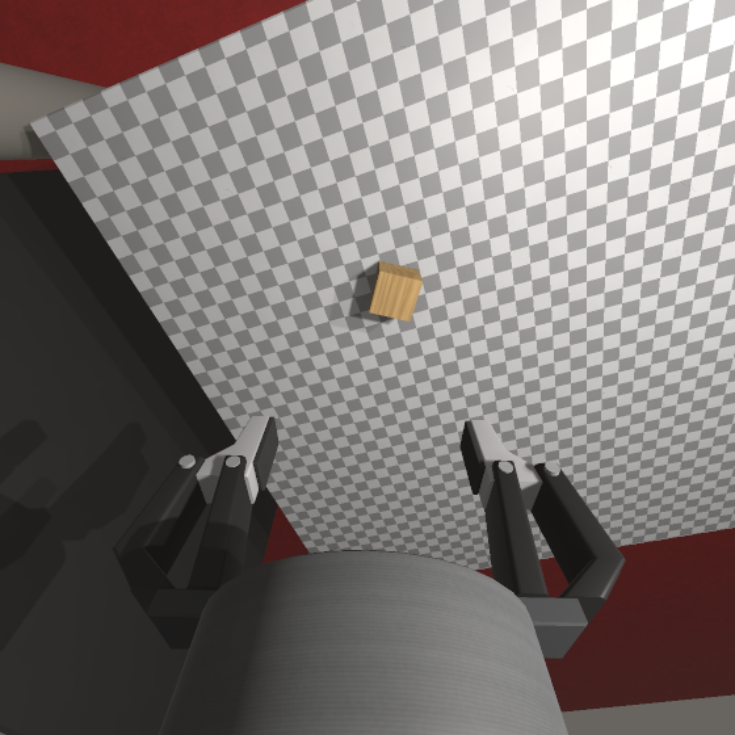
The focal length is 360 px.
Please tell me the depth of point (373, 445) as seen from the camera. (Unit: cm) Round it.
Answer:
57 centimeters
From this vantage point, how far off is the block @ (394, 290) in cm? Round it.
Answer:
40 centimeters
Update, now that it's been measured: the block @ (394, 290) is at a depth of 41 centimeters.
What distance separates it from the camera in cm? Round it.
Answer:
41 centimeters
